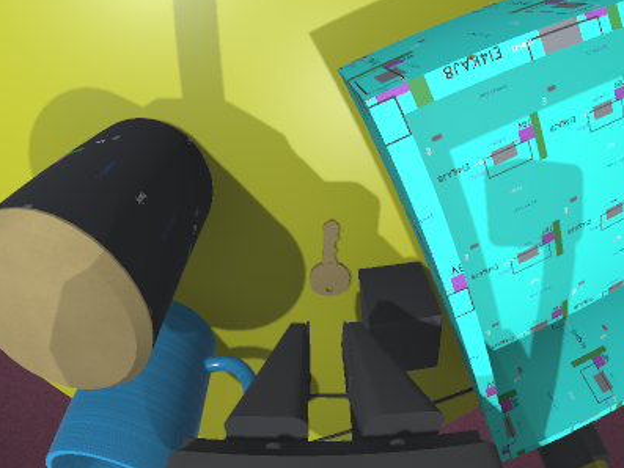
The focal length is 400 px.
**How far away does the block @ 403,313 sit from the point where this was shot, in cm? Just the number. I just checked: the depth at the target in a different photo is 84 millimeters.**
19

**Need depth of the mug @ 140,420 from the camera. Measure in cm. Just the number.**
16.2

